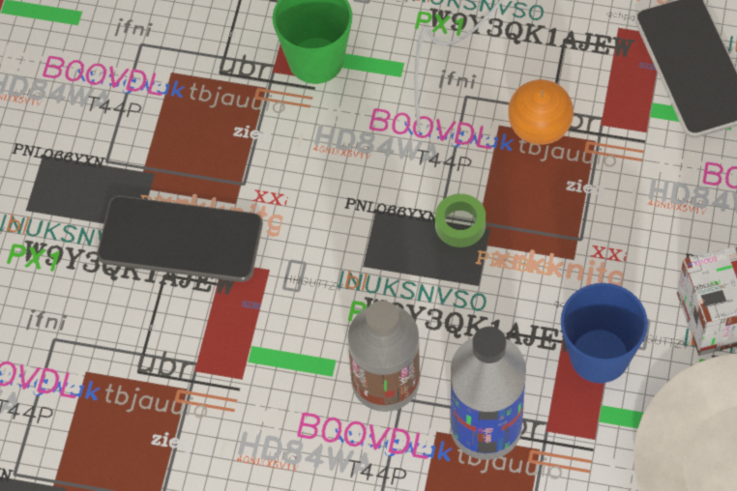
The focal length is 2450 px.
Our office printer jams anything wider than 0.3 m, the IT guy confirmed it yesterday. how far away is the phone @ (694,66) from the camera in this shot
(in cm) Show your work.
Real size ≈ 7.6 cm
Endpoints: (662, 80), (727, 51)
Apparent size = √((727 - 662)² + (80 - 51)²) = 71 px
Depth = focal length × real size / apparent size = 2450 × 7.6 / 71 = 262.3 cm
